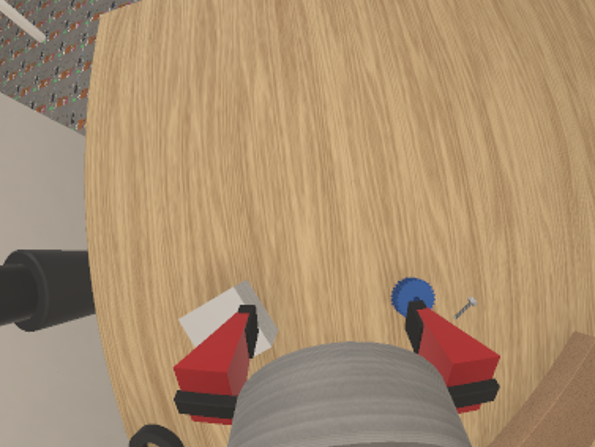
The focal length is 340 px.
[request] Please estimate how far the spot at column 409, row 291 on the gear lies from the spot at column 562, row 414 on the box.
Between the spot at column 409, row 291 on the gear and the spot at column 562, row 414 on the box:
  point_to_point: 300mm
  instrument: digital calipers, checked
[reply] 300mm
